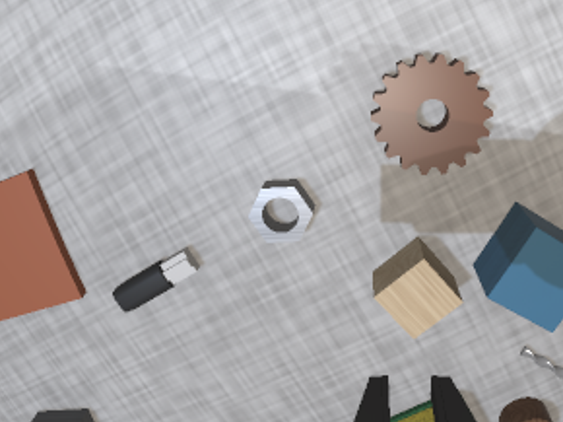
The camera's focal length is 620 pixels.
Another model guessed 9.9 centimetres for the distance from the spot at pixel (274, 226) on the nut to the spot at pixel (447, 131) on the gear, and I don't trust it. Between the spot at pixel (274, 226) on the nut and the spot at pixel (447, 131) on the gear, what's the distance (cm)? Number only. 9
